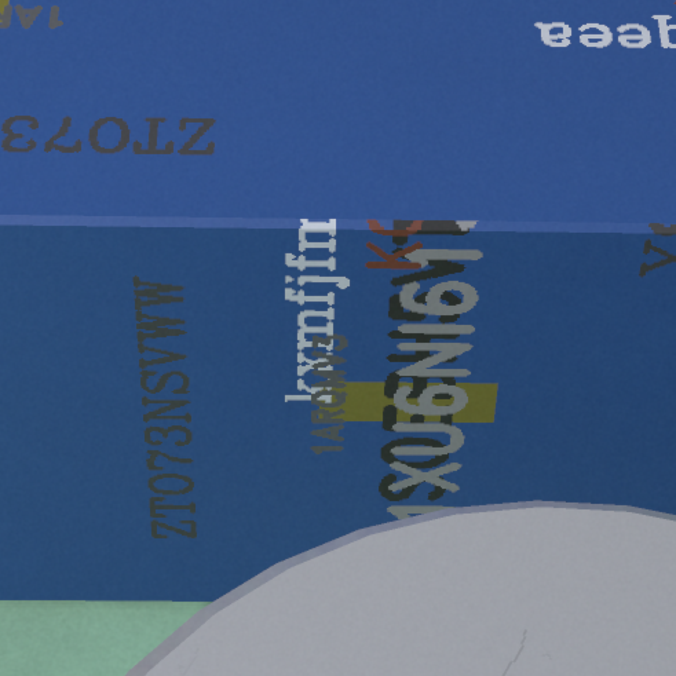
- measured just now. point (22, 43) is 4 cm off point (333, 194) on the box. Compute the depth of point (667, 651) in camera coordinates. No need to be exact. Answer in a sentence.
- In camera coordinates, point (667, 651) has a depth of 15 cm.
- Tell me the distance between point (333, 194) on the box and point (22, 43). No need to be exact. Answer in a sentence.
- A string stretched from point (333, 194) on the box to point (22, 43) would measure 4 cm.
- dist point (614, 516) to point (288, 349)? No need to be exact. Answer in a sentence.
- As the crow flies, point (614, 516) to point (288, 349) is 9 cm.
